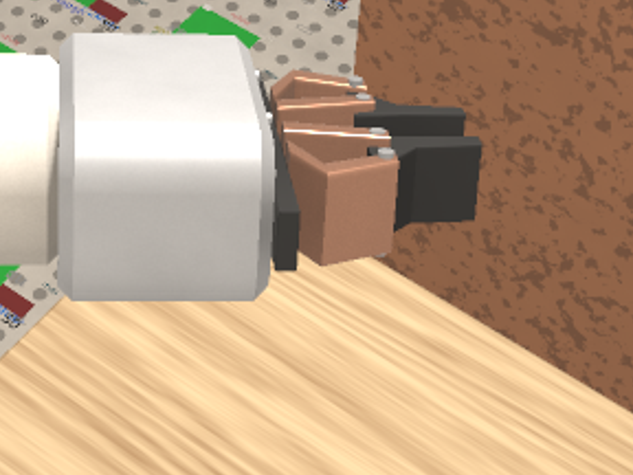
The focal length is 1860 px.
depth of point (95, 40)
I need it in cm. 54.8
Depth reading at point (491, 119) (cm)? 96.3
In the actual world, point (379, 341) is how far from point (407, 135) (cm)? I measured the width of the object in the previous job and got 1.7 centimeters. 27.4
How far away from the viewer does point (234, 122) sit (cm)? 49.4
